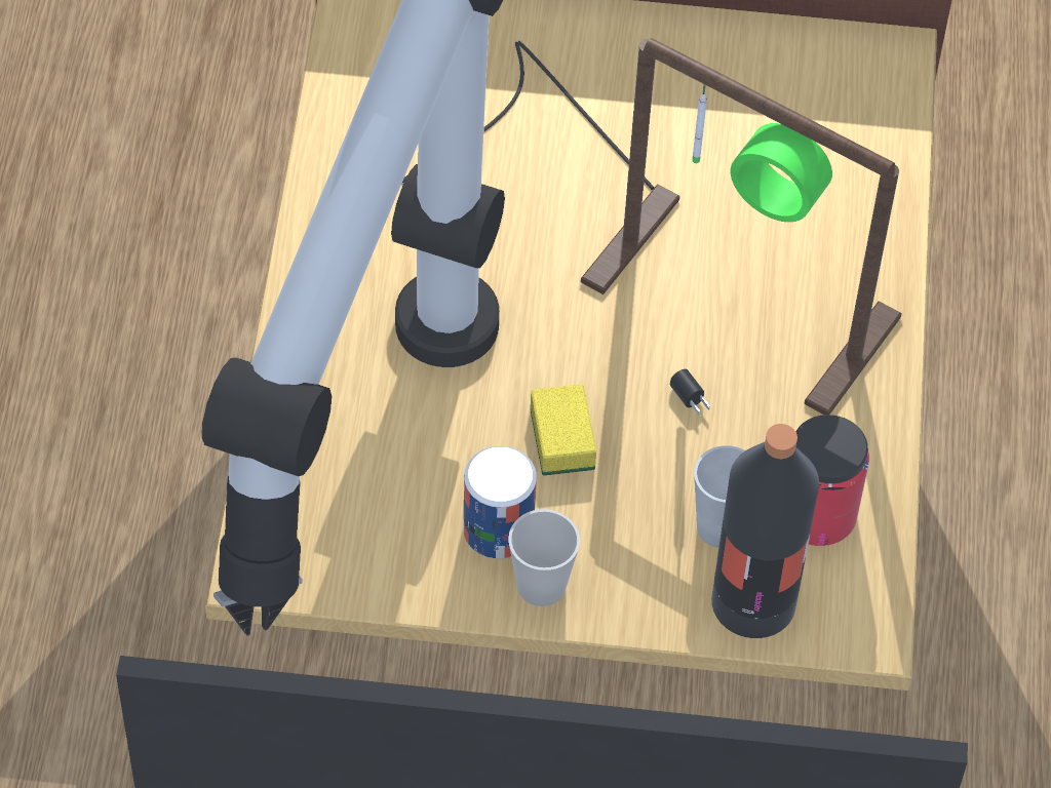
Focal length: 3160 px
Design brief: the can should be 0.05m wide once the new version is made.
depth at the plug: 3.39m
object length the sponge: 0.09m
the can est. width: 0.07m
